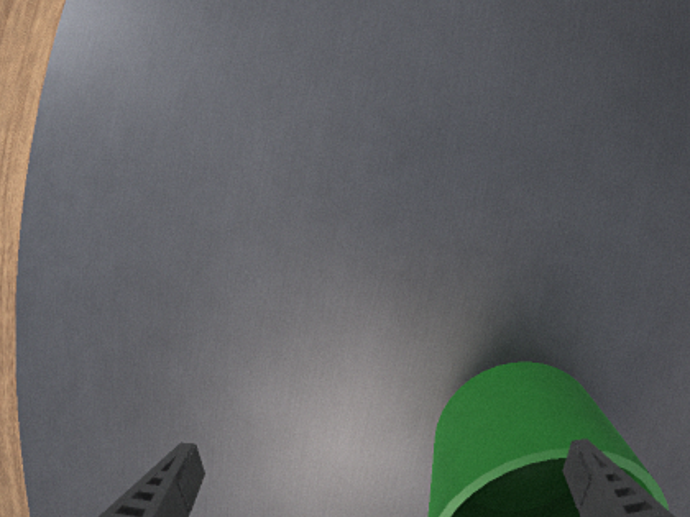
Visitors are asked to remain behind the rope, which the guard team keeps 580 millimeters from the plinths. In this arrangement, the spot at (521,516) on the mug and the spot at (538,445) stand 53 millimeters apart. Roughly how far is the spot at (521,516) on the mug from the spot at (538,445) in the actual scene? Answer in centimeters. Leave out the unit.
5.3
